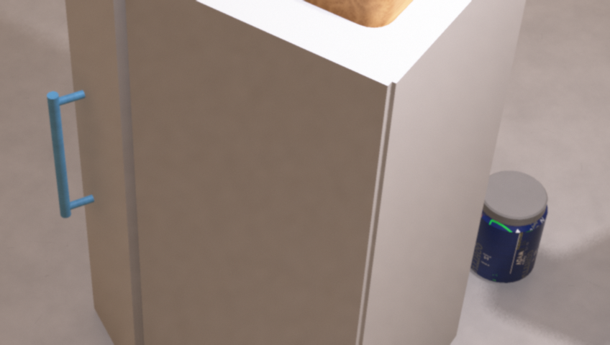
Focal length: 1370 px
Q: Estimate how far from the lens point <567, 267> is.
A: 164.6 centimeters
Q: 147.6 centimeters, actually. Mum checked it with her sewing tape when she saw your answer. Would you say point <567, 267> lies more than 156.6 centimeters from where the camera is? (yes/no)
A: no
